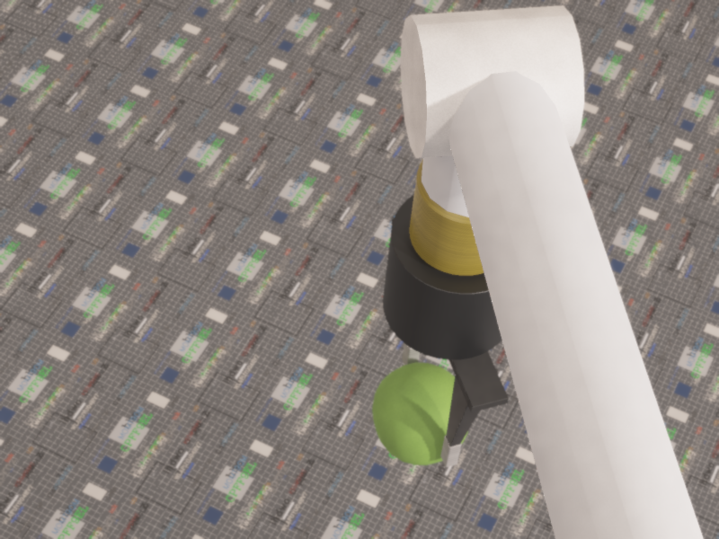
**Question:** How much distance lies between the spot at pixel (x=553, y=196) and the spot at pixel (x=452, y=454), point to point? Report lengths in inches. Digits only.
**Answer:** 12.7

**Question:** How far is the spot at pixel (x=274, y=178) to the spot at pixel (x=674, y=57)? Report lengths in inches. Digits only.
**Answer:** 26.9

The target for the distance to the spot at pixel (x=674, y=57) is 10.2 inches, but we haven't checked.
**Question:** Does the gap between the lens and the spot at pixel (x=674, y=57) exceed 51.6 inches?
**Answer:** yes

